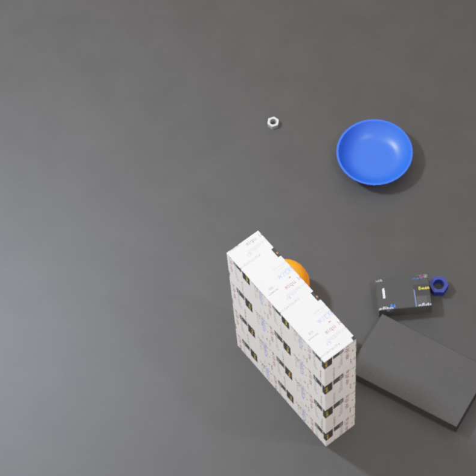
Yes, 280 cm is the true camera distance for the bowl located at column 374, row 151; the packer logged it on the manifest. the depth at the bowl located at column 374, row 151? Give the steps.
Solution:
Depth ≈ 280.0 cm, as given
No estimate is needed, so the answer is 280.0 cm.
